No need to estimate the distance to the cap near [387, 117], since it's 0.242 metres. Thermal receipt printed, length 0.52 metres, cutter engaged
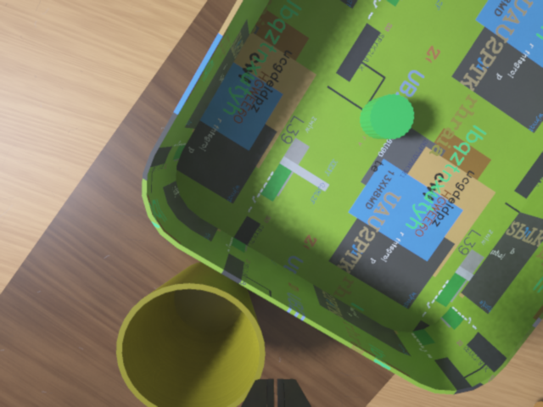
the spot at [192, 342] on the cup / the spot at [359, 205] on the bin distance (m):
0.152
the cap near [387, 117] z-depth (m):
0.242
